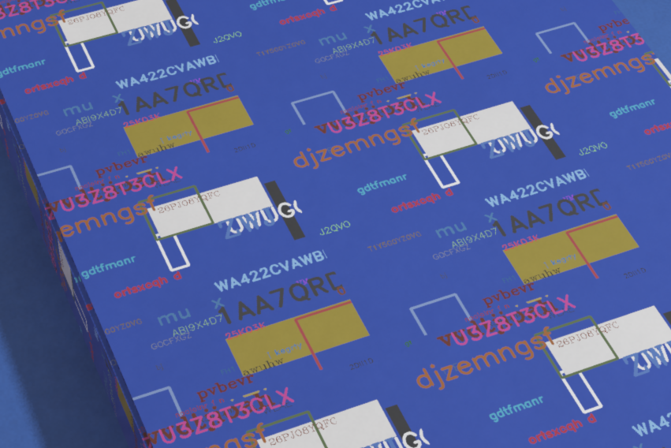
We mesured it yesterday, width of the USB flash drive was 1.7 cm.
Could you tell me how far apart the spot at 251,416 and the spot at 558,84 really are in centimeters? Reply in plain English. The spot at 251,416 and the spot at 558,84 are 10.3 centimeters apart.
